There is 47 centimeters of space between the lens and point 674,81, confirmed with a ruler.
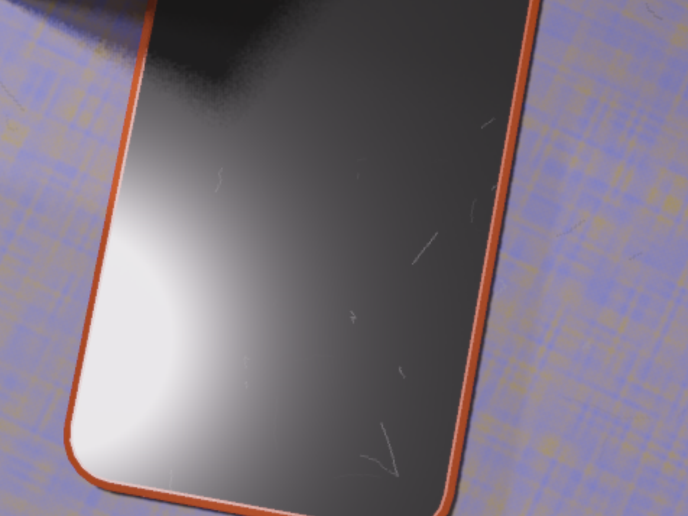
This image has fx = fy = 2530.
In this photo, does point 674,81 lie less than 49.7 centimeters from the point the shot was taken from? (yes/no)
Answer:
Yes
